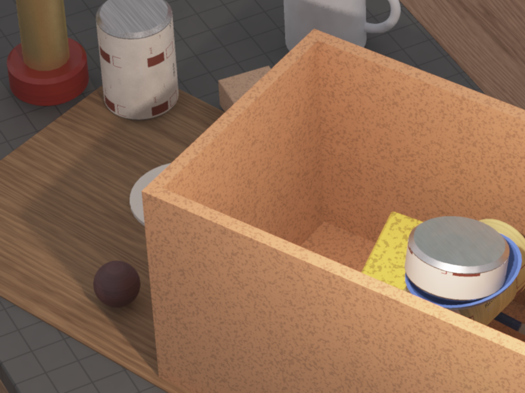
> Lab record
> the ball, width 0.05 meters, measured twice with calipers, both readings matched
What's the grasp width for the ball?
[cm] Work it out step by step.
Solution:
Real span = 5.0 cm (as stated)
Answer: 5.0 cm
